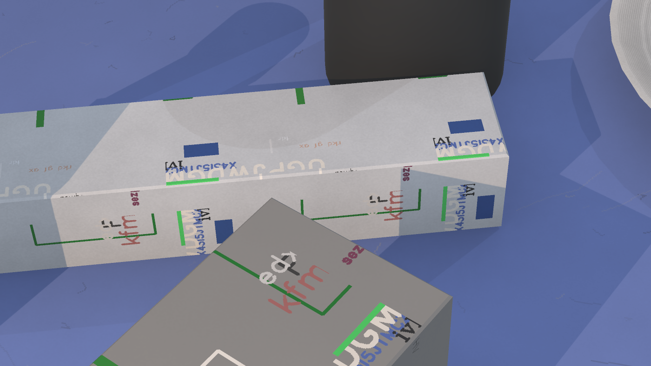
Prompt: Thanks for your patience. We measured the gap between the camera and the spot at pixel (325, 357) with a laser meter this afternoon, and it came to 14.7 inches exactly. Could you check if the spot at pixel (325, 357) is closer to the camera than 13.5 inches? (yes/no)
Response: no

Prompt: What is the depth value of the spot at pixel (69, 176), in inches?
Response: about 18.8 inches

